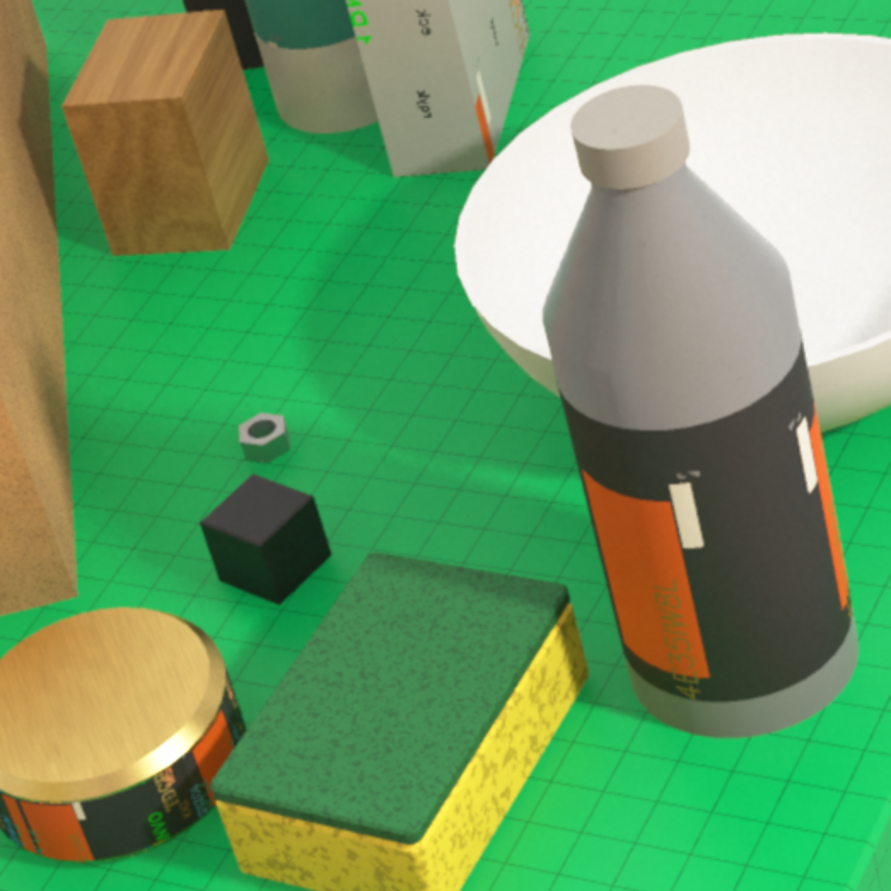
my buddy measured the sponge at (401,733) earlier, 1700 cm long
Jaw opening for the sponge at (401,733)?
7.7 cm.
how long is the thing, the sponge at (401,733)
That 1700 cm doesn't fit this picture. I'd estimate 11.4 cm.
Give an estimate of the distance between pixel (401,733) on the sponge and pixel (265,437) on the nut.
19.9 cm.
